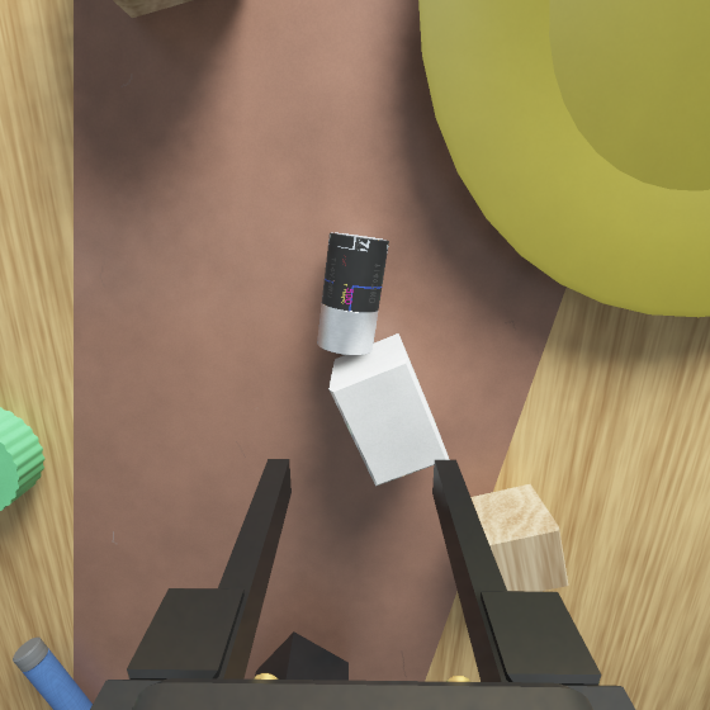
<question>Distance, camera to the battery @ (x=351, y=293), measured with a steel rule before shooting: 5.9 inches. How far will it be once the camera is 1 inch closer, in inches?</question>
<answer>4.9 inches</answer>
